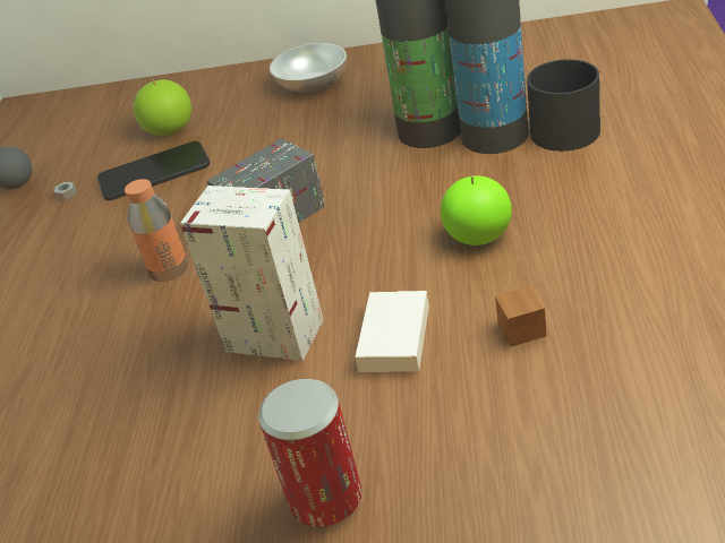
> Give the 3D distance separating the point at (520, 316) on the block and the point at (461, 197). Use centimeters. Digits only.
17.7
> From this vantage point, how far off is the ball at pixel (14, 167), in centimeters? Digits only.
133.3
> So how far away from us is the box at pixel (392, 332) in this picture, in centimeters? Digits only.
96.7
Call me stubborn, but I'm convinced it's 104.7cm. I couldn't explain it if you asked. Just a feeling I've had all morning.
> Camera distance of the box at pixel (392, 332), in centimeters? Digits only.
96.7
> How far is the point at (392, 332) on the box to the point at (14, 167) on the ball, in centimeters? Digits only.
66.6
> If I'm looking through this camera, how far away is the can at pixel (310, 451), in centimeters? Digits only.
75.8
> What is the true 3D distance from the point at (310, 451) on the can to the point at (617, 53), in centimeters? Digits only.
87.6
